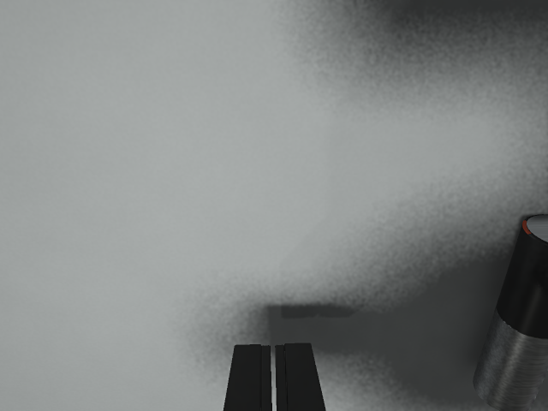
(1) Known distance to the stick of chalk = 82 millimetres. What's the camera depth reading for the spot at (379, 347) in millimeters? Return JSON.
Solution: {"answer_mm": 112}
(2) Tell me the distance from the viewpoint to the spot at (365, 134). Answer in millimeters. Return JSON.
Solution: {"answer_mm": 82}
